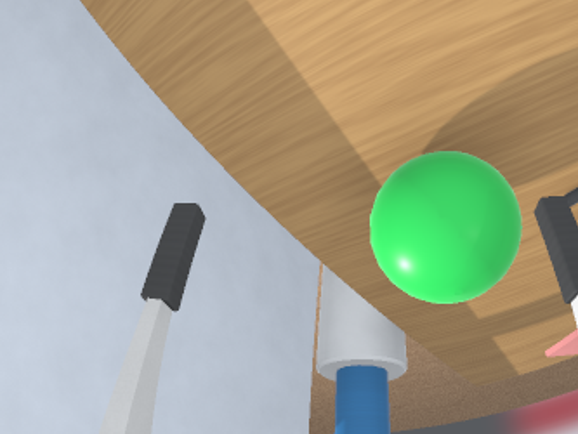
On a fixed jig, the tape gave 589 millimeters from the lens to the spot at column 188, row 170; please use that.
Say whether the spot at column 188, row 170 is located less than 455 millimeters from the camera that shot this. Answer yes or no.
no
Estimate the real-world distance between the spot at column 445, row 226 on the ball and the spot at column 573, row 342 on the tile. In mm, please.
351 millimeters
